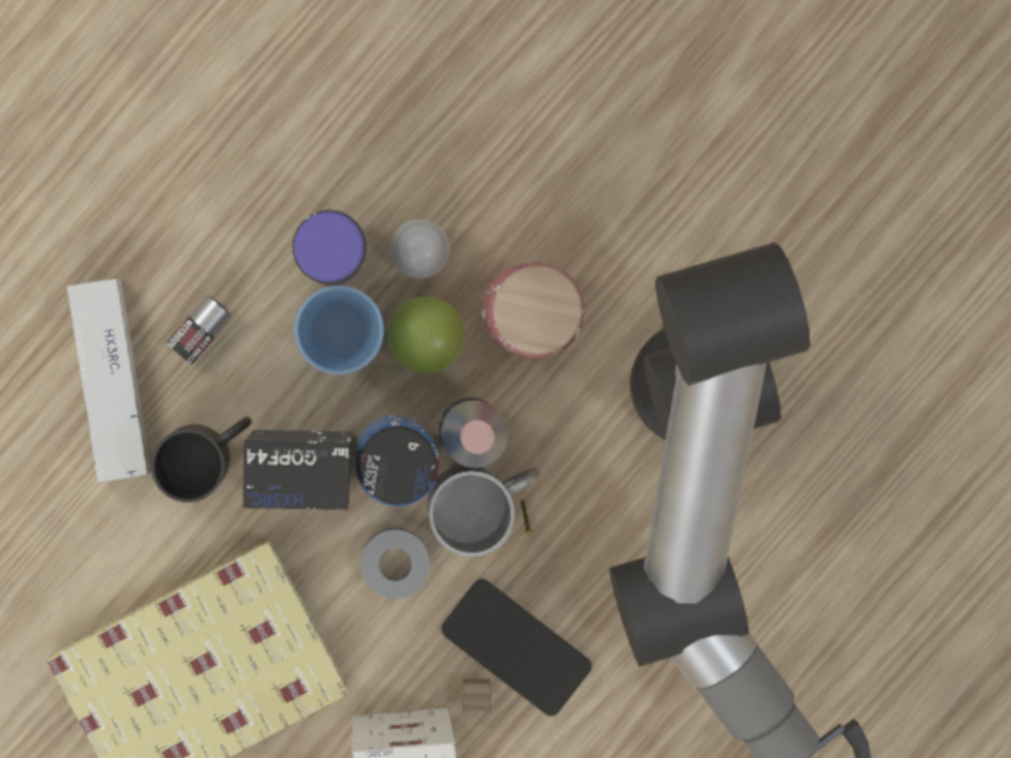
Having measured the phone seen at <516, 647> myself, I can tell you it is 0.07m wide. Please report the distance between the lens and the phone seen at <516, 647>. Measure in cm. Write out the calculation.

Actual size: about 7.0 cm (your figure)
Edge pixels: (495, 674), (537, 620)
Size in pixels = sqrt((537 - 495)^2 + (674 - 620)^2) = 68 px
Focal length: about 2180 px
Depth = focal length * actual size / size in pixels = 2180 * 7.0 / 68 = 224.4 cm
